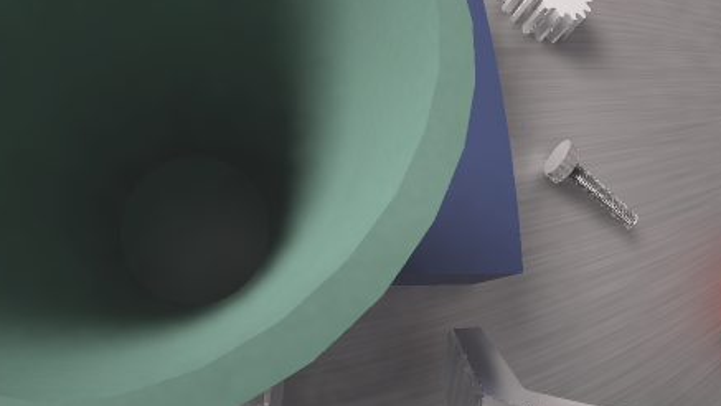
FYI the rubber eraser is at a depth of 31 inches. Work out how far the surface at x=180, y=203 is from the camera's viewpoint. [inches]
4.5 inches
